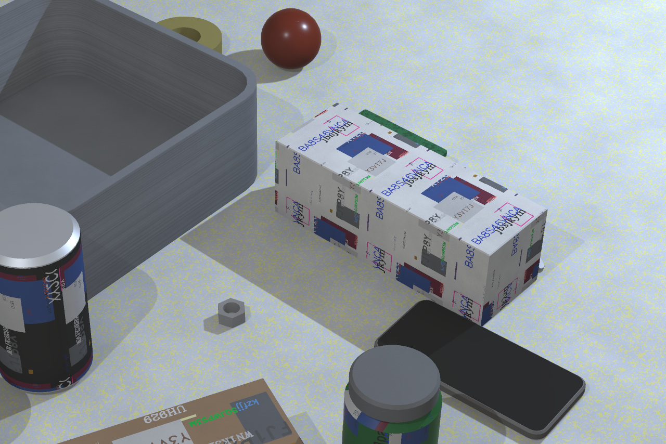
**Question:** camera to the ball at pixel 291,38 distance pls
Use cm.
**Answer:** about 130 cm

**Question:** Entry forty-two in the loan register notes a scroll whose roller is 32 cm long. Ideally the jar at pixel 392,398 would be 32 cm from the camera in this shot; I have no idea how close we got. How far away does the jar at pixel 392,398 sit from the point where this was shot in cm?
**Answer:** about 87 cm

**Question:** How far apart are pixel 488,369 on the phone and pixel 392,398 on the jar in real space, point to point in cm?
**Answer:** about 17 cm

